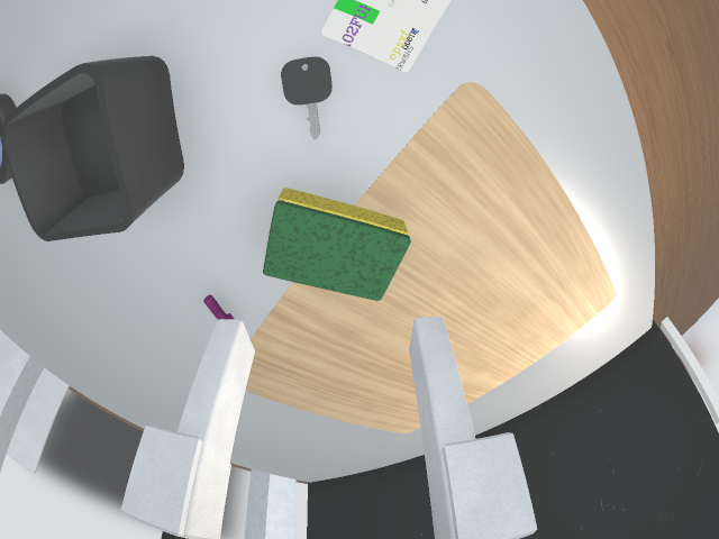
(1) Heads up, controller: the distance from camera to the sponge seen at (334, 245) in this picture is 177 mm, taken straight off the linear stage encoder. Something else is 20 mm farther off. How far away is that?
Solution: 197 mm
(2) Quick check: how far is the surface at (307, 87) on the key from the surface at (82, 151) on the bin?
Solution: roughly 183 mm
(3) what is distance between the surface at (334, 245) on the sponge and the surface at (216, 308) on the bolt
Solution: roughly 131 mm
